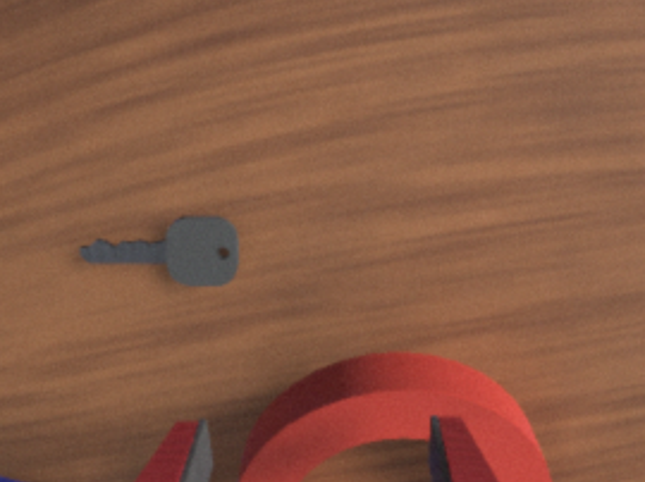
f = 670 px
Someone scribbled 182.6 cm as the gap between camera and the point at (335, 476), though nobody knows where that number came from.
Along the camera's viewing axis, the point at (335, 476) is 22.8 cm out.
